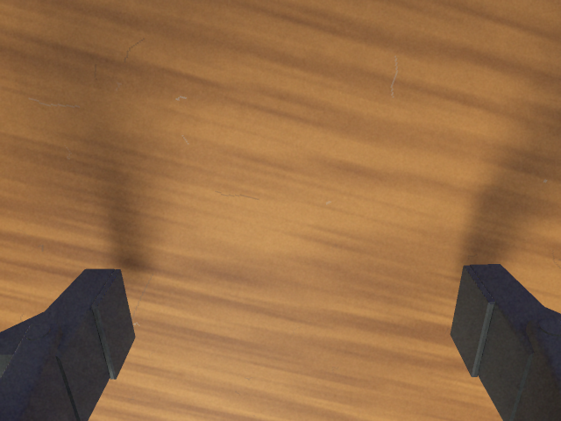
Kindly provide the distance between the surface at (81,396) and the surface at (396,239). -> Close to 90 mm.
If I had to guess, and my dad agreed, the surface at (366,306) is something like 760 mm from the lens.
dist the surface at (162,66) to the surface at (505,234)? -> About 103 mm.
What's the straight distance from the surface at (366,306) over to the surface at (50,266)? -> My estimate is 98 mm.
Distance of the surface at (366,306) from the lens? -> I'd estimate 134 mm.
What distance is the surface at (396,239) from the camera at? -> Close to 123 mm.
